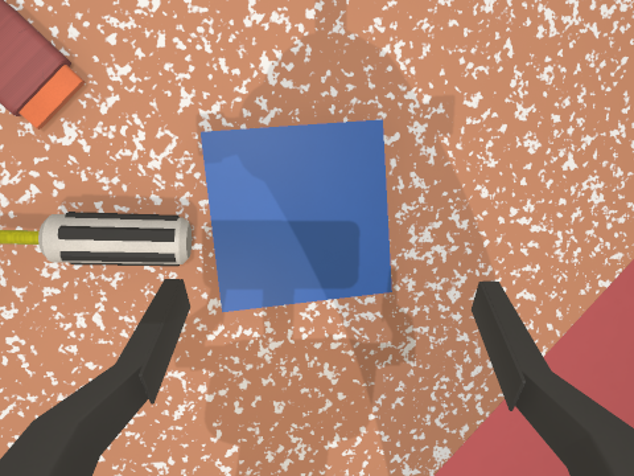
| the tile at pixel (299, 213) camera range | 0.219 meters. |
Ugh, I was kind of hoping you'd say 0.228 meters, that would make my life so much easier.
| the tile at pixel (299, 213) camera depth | 0.219 meters. |
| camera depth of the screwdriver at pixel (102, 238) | 0.192 meters. |
